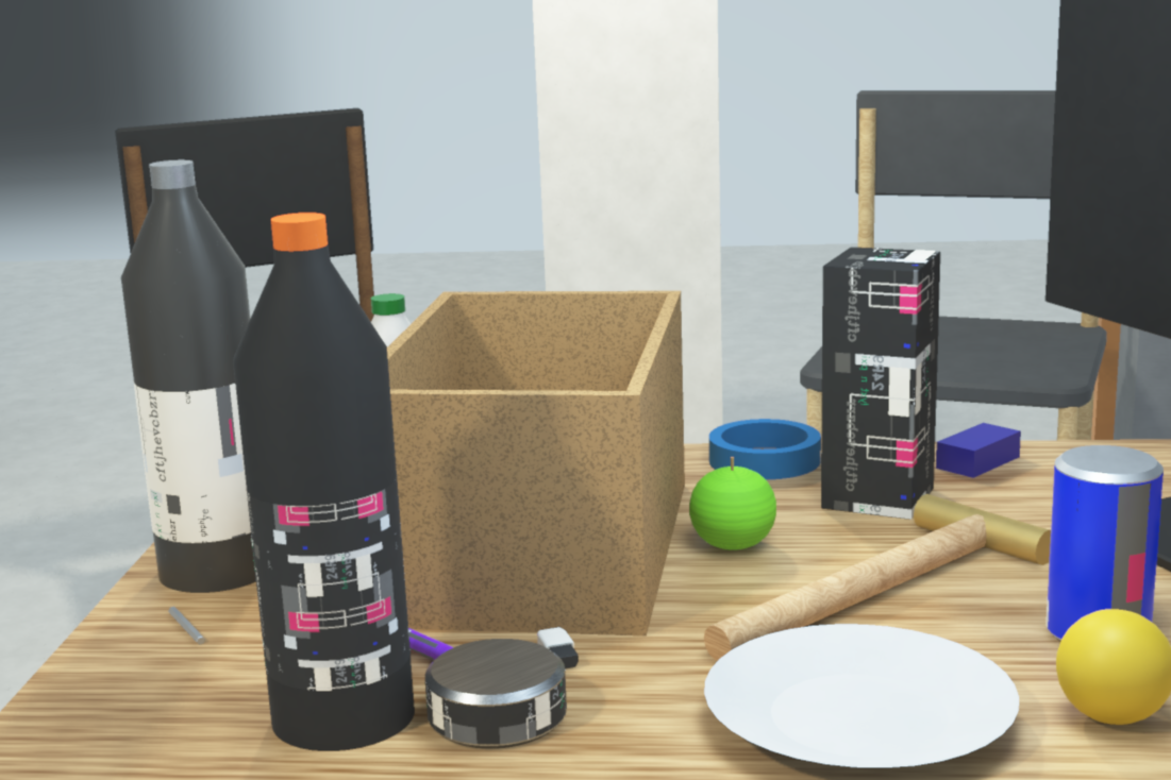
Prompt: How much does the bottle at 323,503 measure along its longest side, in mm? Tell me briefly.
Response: Around 316 mm long.

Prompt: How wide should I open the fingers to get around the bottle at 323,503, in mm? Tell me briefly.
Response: My estimate is 85 mm.

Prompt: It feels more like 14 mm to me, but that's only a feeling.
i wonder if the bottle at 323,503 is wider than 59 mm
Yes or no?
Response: yes

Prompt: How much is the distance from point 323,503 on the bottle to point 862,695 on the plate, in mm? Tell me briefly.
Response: roughly 349 mm

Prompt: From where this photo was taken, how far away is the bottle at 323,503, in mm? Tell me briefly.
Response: 902 mm.

